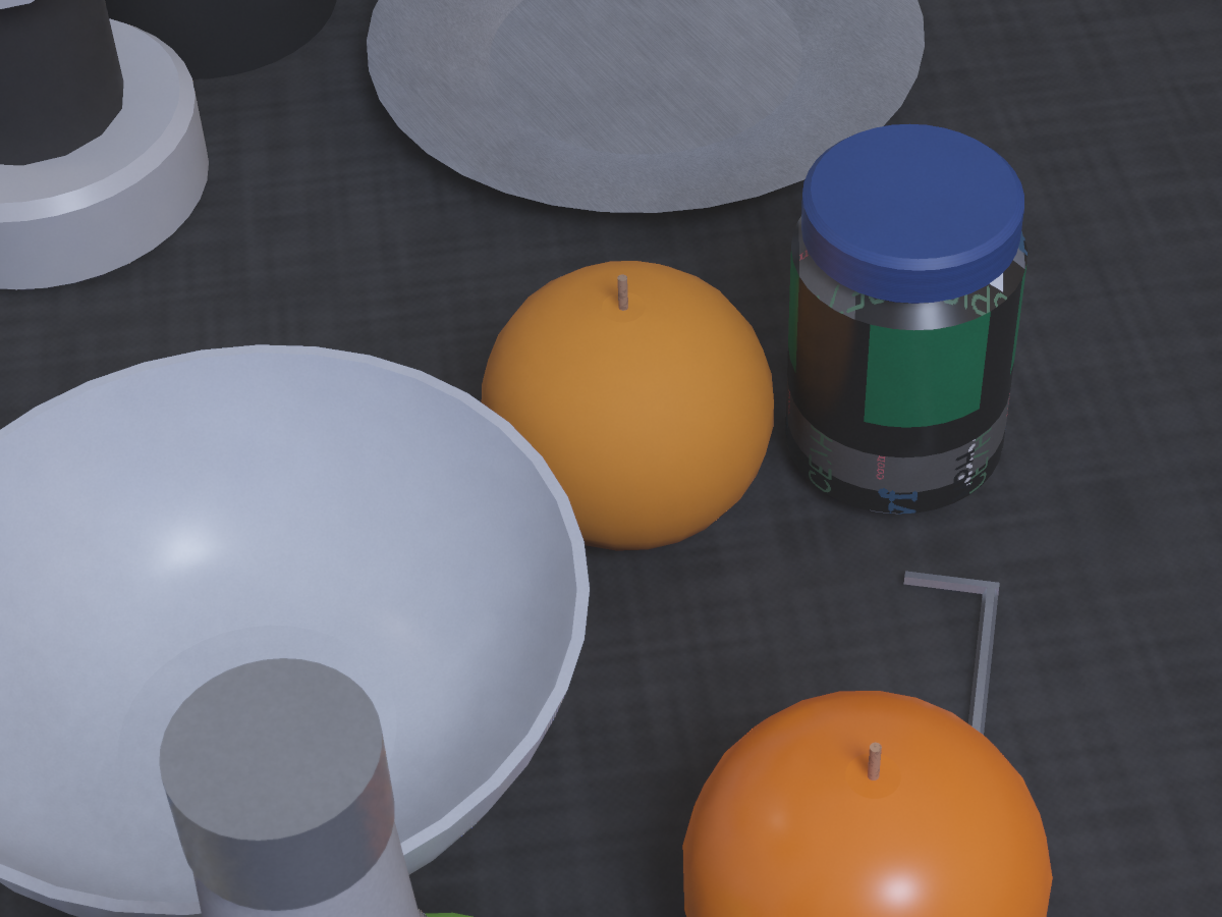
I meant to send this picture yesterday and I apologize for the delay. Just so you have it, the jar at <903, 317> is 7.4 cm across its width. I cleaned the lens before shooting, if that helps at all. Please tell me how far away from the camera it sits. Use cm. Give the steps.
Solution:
Actual size ≈ 7.4 cm, as given
Endpoints: (790, 315), (1019, 322)
Size in pixels = √((1019 − 790)² + (322 − 315)²) = 229 px
Focal length ≈ 2360 px
Depth = focal length × actual size ÷ size in pixels = 2360 × 7.4 ÷ 229 = 76.3 cm
